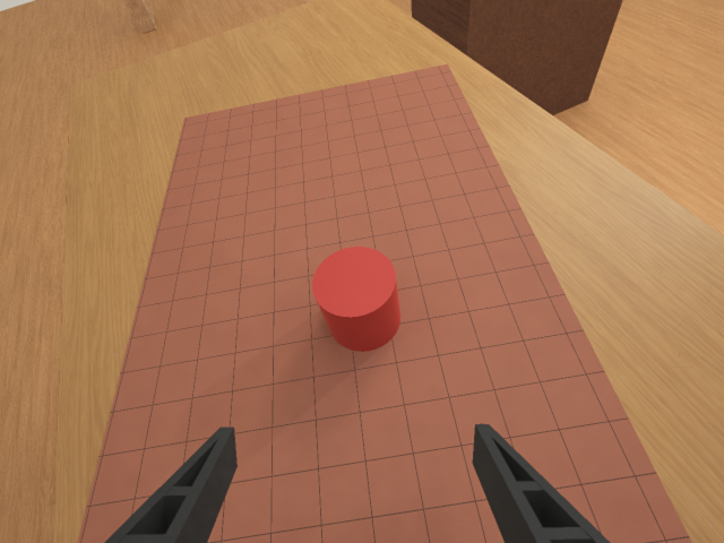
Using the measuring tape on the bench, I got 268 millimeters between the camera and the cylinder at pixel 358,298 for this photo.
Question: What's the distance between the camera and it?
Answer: 268 millimeters.

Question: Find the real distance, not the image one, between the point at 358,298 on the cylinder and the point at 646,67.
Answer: 1962 millimeters.

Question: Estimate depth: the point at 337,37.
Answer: 618 millimeters.

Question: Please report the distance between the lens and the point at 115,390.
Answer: 316 millimeters.

